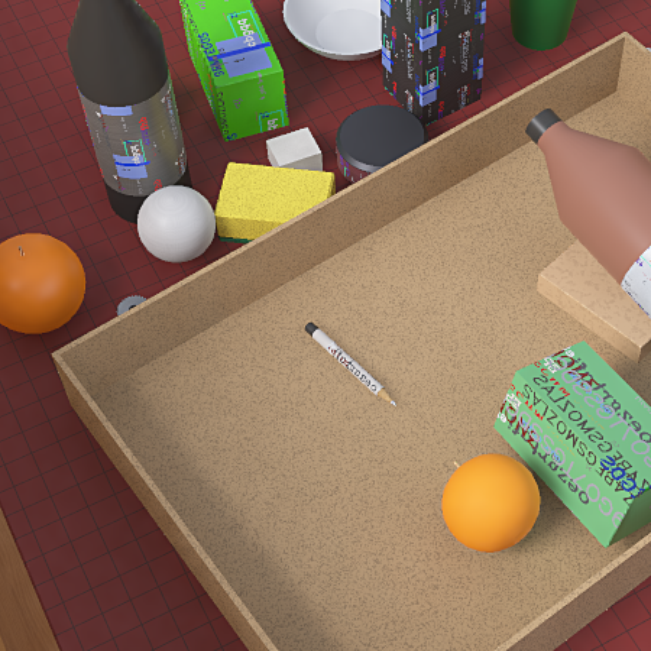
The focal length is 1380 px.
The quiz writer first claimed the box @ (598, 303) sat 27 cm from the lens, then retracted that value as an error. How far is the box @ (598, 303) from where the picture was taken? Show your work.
Physical span ~ 4.4 cm
Edges: (583, 323), (620, 286)
Span in the image = sqrt((620 - 583)**2 + (323 - 286)**2) = 52 px
Distance = focal length * physical span / span in the image = 1380 * 4.4 / 52 = 116.8 cm
